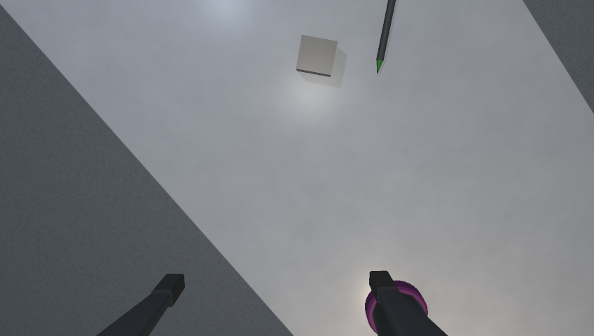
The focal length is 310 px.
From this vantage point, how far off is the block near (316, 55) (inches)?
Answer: 15.3 in
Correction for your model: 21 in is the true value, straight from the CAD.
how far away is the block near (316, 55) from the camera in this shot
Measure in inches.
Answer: 21 in
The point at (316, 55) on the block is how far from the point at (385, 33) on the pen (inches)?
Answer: 5.1 in
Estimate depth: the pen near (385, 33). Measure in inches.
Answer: 21.5 in
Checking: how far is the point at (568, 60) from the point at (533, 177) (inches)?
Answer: 64.7 in
